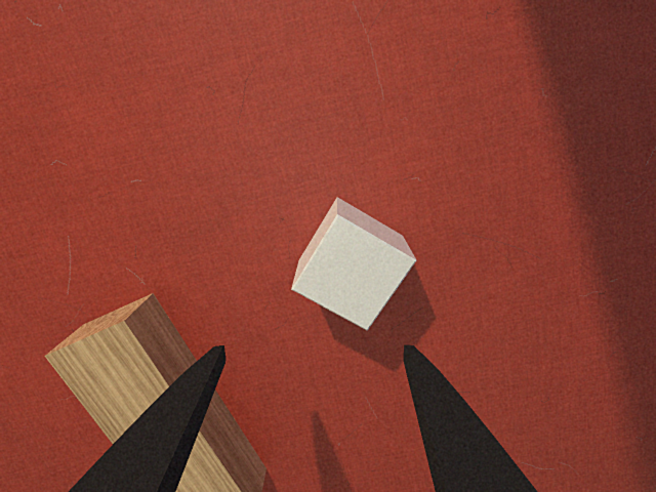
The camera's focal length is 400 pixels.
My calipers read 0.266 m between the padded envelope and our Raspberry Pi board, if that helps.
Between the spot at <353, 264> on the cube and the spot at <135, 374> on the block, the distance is 0.119 m.
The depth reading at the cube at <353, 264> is 0.163 m.
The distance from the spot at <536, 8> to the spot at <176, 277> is 0.207 m.
